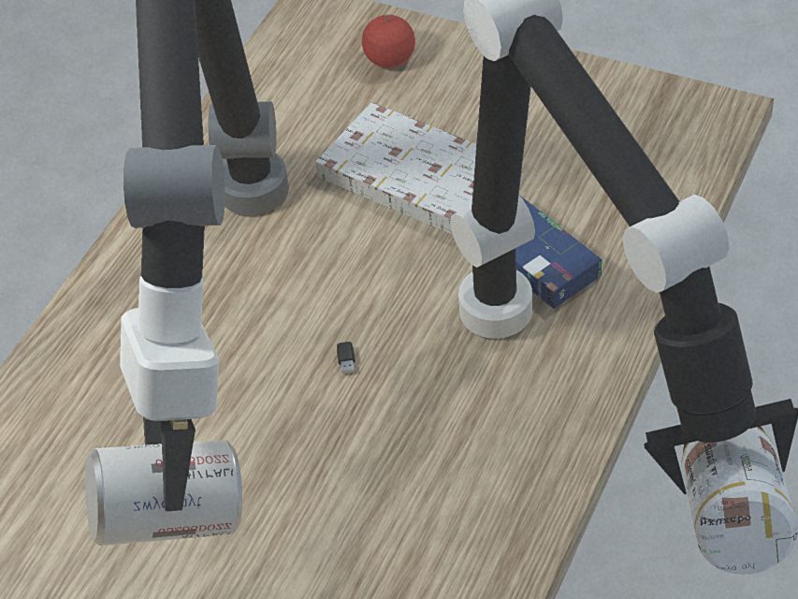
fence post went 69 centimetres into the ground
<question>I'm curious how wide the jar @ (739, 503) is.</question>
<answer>8 centimetres</answer>
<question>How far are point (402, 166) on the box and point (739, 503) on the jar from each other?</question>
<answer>64 centimetres</answer>
